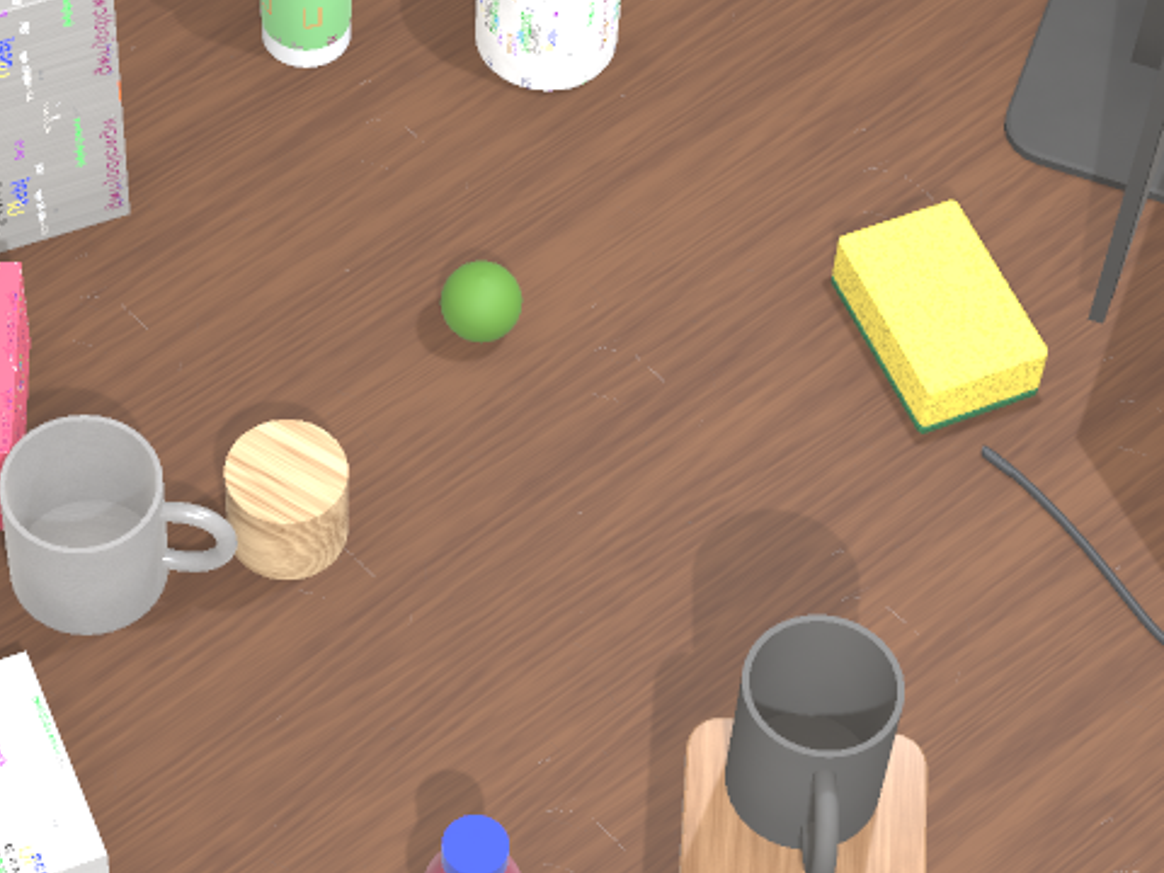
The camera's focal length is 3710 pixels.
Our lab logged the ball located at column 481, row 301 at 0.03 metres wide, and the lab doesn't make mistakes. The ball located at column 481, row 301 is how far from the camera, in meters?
1.43
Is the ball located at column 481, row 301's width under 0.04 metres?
Yes.
